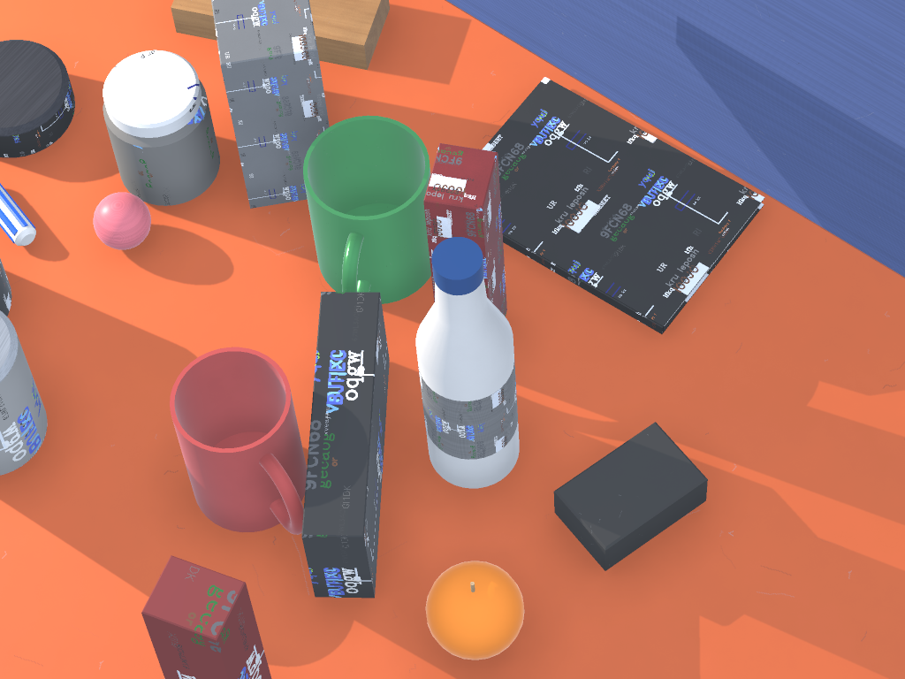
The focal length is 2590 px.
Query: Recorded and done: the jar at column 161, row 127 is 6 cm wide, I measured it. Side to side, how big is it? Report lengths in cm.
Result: 6
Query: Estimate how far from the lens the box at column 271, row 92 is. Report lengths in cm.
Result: 147
